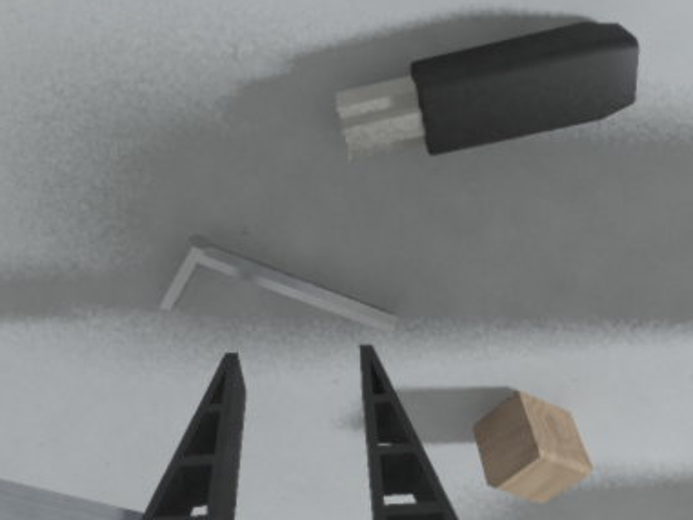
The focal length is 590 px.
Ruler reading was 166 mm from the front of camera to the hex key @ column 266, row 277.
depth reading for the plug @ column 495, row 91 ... 121 mm.
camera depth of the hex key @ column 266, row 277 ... 166 mm.
